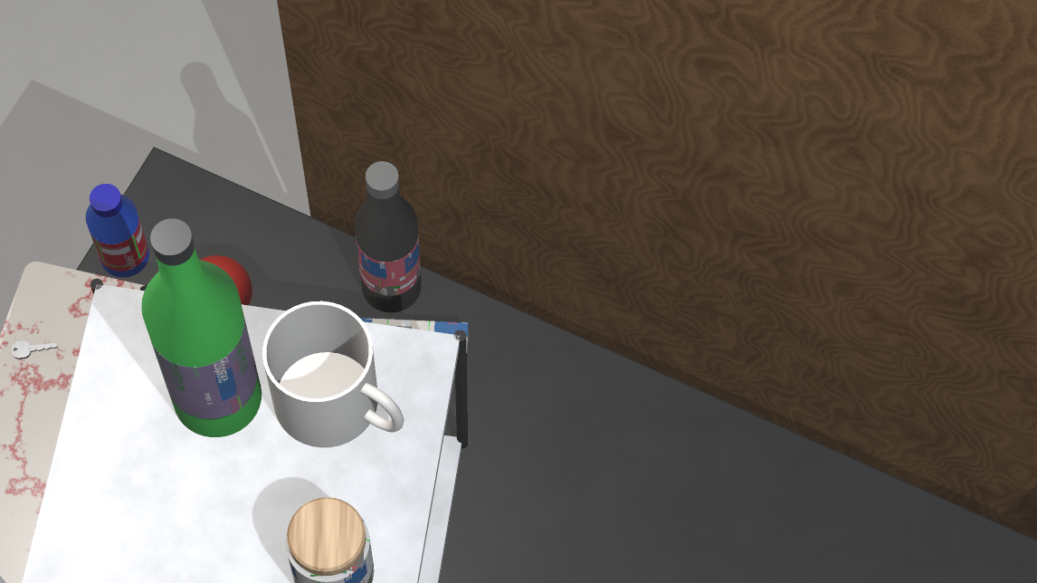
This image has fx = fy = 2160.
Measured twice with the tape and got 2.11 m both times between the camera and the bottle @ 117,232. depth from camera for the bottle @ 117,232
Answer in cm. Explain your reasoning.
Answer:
Distance from the camera = 211.0 cm (from the question)
So the depth is 211.0 cm.
